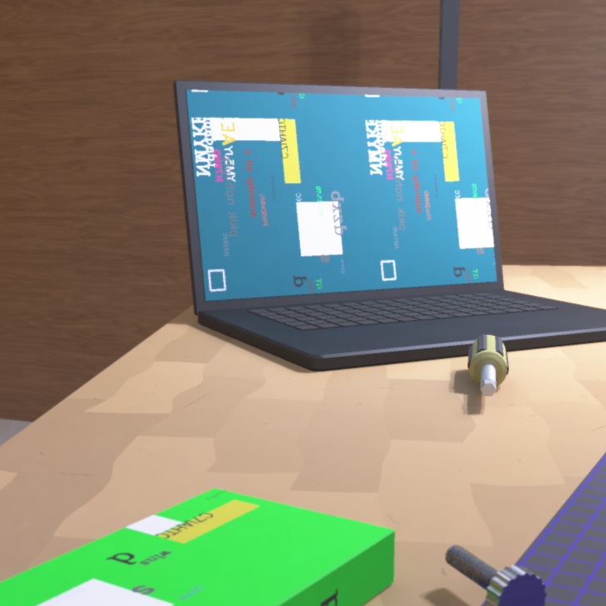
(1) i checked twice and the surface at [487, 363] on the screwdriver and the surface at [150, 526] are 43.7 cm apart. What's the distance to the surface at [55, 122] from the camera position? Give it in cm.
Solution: ~425.2 centimeters
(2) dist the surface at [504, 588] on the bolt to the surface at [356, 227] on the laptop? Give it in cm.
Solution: ~86.3 centimeters
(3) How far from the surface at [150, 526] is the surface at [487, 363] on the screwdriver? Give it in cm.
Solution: 43.7 centimeters
